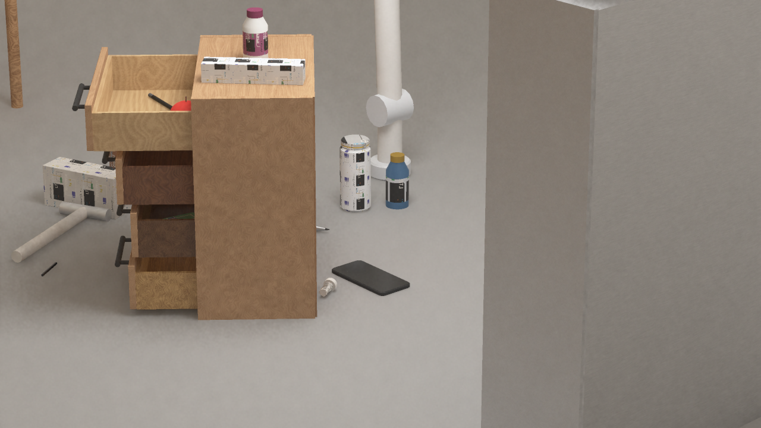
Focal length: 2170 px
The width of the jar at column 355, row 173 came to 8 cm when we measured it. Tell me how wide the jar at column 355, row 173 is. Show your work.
Real size = 8.0 cm, as given
So the width is 8.0 cm.
